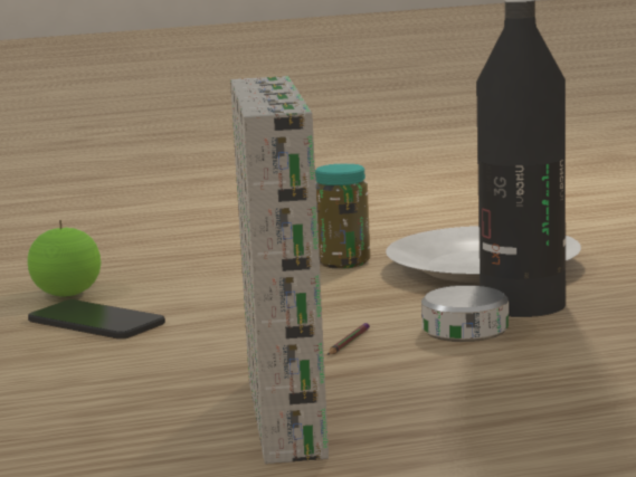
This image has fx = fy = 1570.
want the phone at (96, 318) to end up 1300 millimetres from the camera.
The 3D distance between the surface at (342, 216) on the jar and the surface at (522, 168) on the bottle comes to 295 millimetres.
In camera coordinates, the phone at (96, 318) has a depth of 1614 millimetres.
